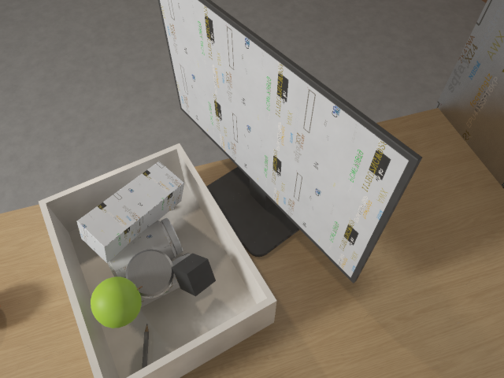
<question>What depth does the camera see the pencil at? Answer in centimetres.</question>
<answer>~73.5 centimeters</answer>
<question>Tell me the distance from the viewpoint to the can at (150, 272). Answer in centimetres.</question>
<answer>~72.7 centimeters</answer>
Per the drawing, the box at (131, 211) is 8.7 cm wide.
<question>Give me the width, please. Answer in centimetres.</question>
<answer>8.7 centimeters</answer>
